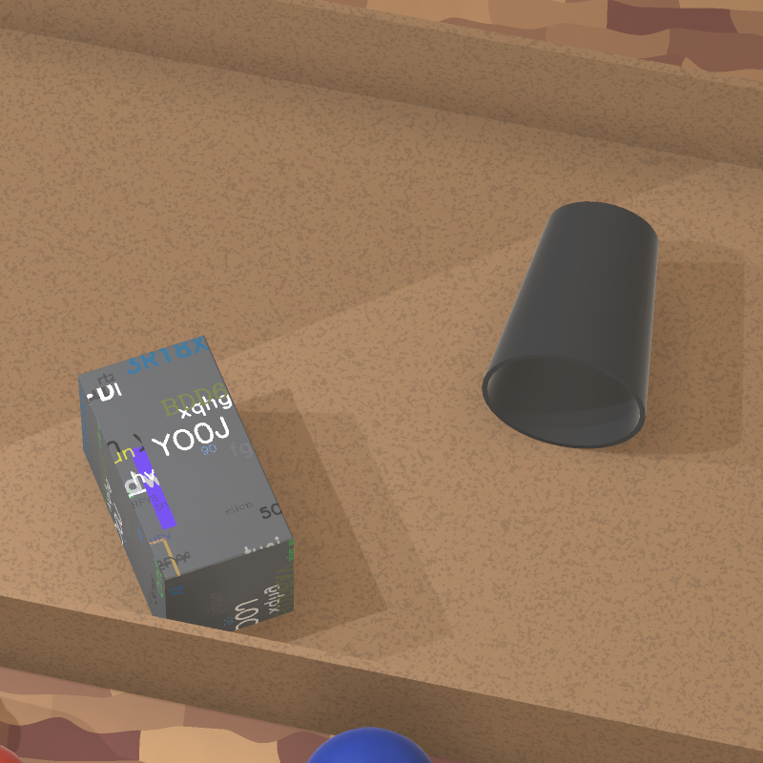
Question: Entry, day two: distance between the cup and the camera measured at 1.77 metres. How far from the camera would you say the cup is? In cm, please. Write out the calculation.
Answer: Distance from the camera ≈ 177.0 cm (given)
There's nothing to calculate: the depth is 177.0 cm.
